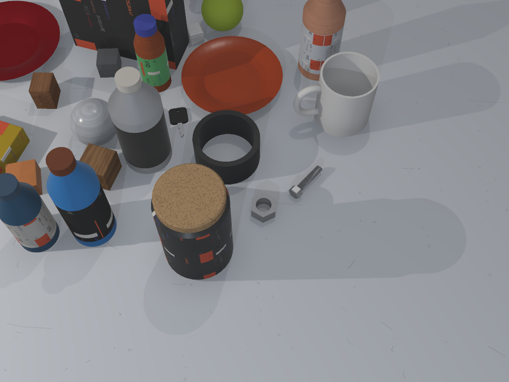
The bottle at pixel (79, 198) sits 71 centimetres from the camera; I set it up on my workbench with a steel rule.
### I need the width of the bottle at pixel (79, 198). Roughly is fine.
About 6 centimetres

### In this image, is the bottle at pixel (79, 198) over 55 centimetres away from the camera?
Yep

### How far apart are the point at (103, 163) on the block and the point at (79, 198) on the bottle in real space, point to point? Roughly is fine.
About 13 centimetres

